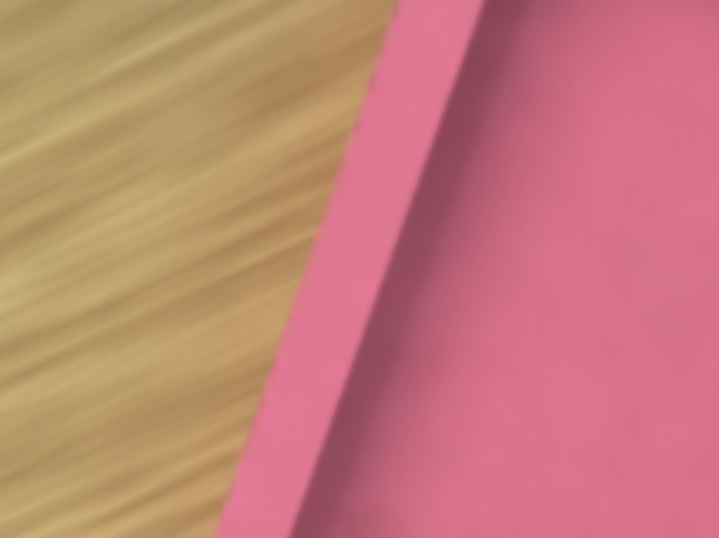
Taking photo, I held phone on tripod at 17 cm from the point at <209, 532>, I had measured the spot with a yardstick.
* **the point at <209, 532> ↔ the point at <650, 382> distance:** 5 cm
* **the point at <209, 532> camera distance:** 17 cm
